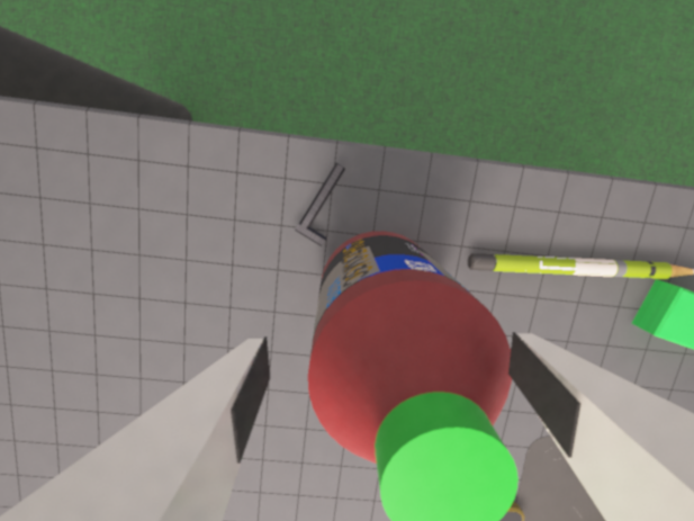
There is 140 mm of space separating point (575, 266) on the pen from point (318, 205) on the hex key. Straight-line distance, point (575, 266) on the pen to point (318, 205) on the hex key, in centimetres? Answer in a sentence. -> It comes to 14 cm.
